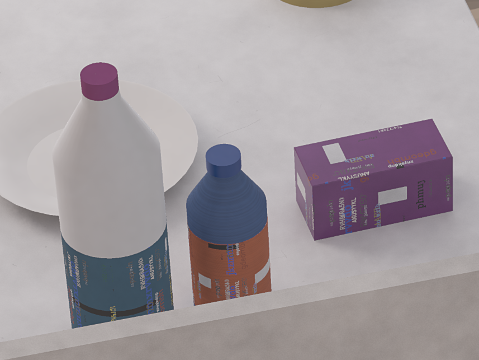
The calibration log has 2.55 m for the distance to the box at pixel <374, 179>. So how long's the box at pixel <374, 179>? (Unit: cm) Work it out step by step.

Depth ≈ 255.0 cm (from the question)
Edge pixels: (295, 195), (452, 162)
Apparent span = √((452 - 295)² + (195 - 162)²) = 160 px
Focal length ≈ 2810 px
Physical span = depth × apparent span / focal length = 255.0 × 160 / 2810 = 14.5 cm
